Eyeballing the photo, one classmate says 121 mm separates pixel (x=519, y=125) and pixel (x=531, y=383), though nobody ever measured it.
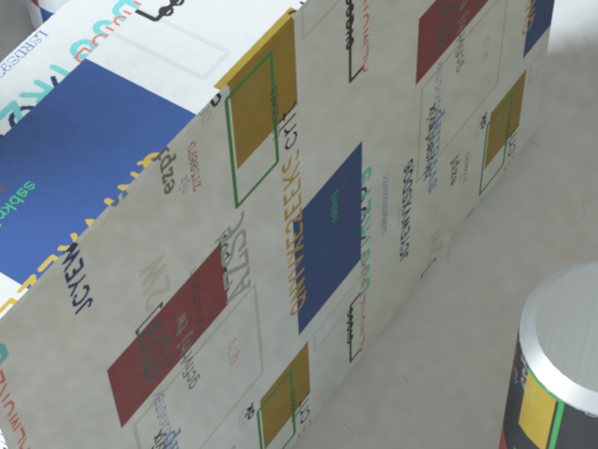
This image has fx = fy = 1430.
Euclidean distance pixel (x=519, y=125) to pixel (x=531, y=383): 217 mm
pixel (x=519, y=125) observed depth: 603 mm
